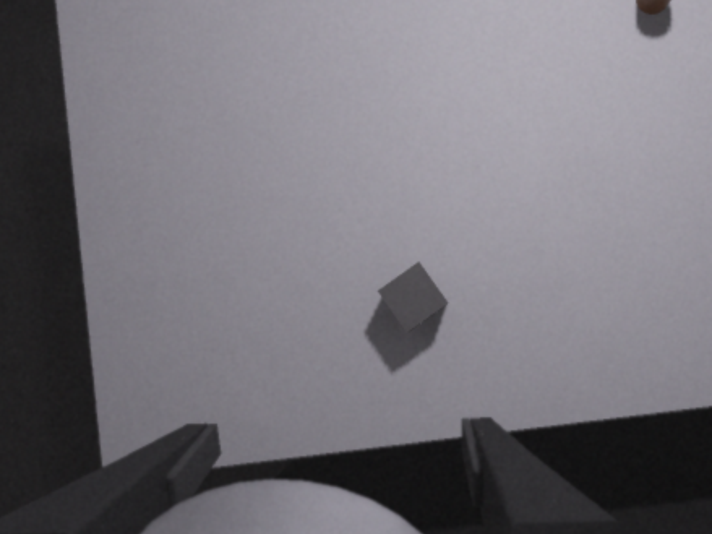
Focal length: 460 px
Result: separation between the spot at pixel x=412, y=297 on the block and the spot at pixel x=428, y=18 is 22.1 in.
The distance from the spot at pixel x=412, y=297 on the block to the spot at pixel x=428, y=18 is 22.1 in.
